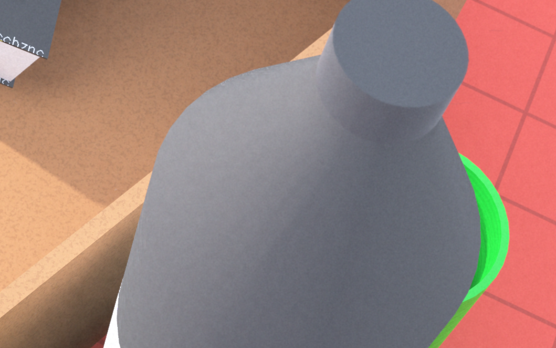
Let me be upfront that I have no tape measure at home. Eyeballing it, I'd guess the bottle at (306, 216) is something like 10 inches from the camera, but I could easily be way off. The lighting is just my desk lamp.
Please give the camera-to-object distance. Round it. roughly 13 inches
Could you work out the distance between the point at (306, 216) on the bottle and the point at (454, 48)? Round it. roughly 2 inches
